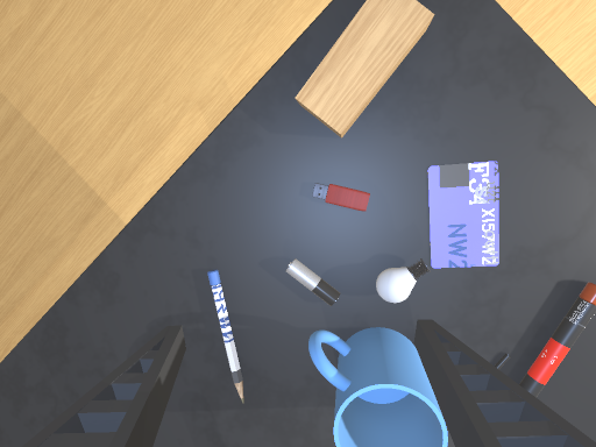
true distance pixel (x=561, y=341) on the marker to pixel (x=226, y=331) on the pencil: 28cm
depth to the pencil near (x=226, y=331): 33.1cm
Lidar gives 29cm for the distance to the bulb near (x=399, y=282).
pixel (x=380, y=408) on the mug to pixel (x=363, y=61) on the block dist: 29.6cm
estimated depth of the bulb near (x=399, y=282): 29cm
